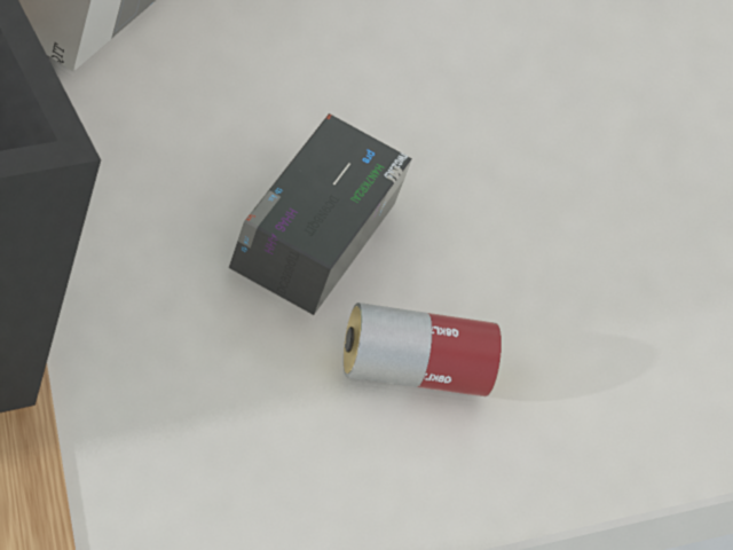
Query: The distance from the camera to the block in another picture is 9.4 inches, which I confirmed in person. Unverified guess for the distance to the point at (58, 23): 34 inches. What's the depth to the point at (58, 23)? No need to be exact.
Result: I'd estimate 39 inches.
